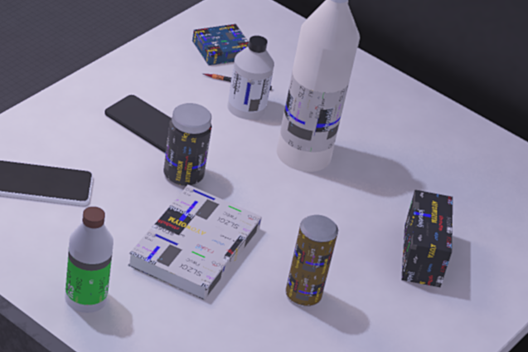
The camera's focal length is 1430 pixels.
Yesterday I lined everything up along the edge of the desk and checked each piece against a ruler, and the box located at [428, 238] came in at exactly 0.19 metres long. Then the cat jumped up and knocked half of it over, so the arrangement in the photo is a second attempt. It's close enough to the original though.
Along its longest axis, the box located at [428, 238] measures 0.19 metres.
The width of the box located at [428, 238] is 0.1 metres.
